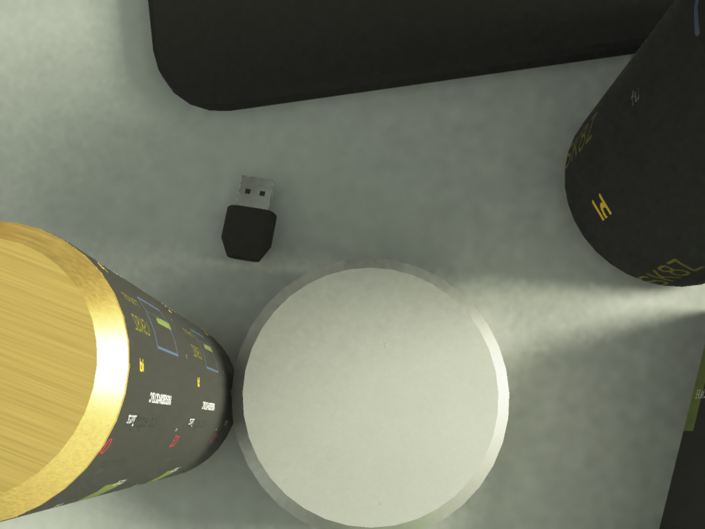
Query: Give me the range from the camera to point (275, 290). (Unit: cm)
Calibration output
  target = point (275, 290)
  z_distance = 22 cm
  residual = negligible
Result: 22 centimetres
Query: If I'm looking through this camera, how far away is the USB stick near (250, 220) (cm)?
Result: 21.6 centimetres
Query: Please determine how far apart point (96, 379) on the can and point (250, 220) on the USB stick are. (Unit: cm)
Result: 11.7 centimetres
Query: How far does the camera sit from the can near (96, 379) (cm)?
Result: 10.3 centimetres
